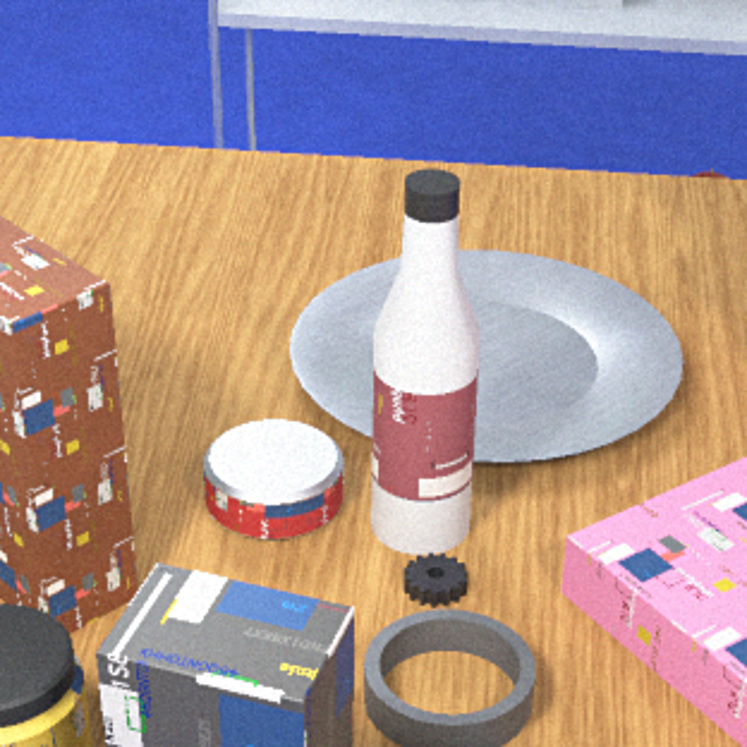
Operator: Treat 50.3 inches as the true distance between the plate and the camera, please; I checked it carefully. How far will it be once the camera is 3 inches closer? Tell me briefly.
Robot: That would be 47.3 inches.
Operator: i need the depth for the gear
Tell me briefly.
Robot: 41.9 inches from the camera.
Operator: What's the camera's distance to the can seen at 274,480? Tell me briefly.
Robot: The camera is 43.2 inches from the can seen at 274,480.
